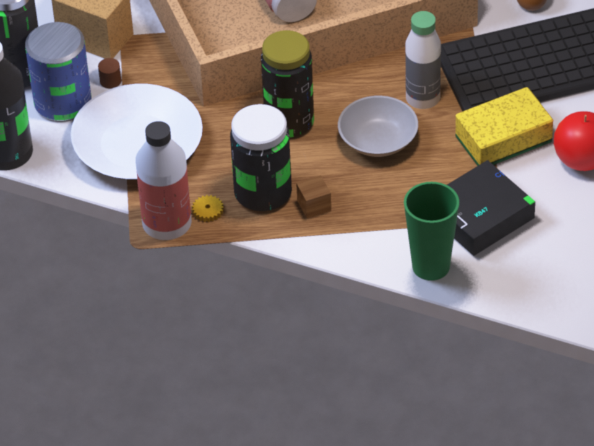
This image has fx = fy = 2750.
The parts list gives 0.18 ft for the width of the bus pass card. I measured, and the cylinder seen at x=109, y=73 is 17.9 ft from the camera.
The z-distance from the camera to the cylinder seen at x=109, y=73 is 17.9 ft.
